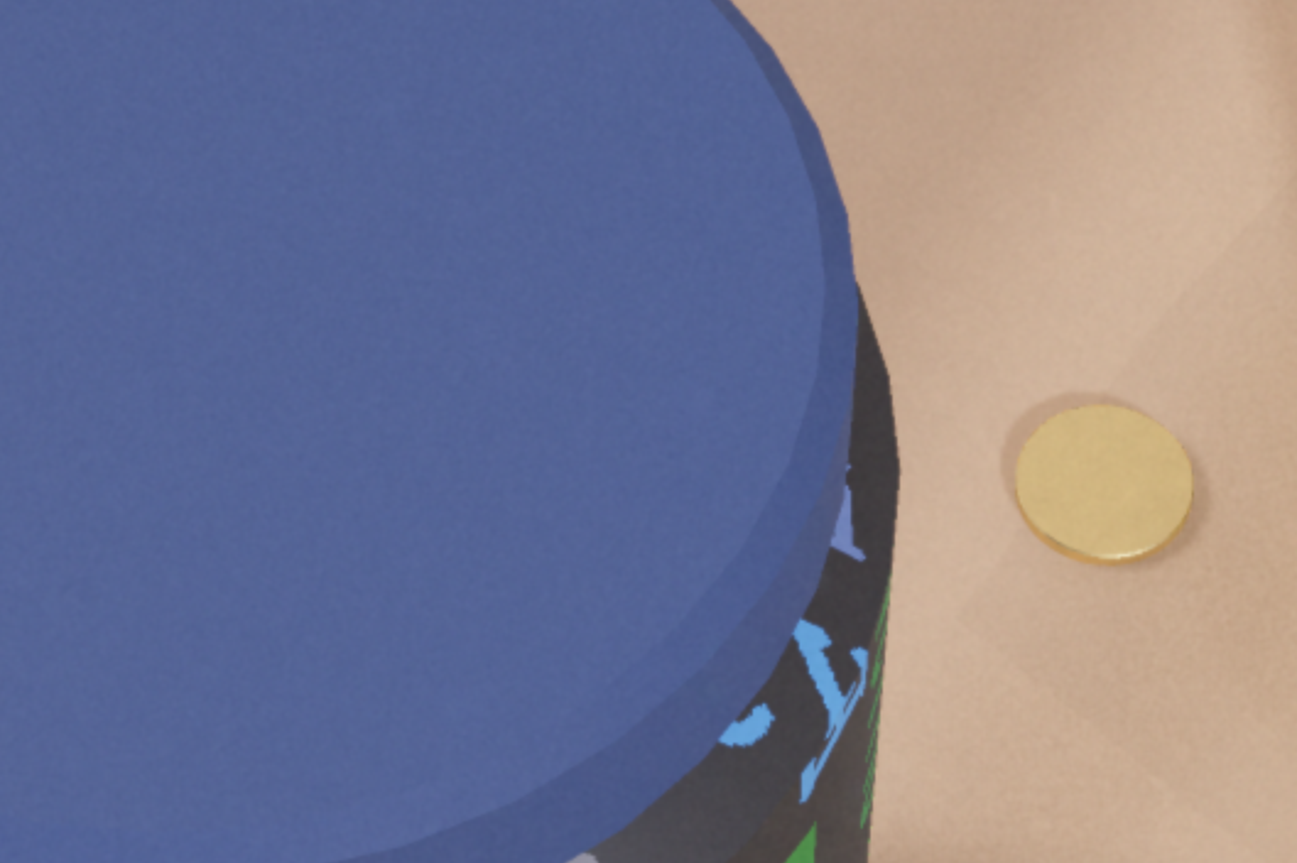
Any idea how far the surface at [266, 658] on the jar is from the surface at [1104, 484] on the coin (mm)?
179mm.
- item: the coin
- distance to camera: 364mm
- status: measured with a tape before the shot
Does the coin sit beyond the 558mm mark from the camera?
No.
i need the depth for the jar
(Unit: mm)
195mm.
